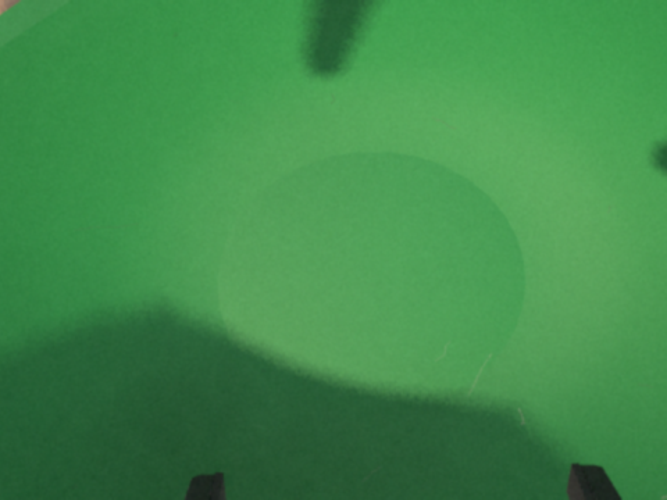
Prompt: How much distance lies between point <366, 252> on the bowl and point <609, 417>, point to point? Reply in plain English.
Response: Measured in 3D, the distance from point <366, 252> on the bowl to point <609, 417> is 70 millimetres.

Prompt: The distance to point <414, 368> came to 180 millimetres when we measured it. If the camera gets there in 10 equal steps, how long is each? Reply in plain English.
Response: That would be 18 millimetres.

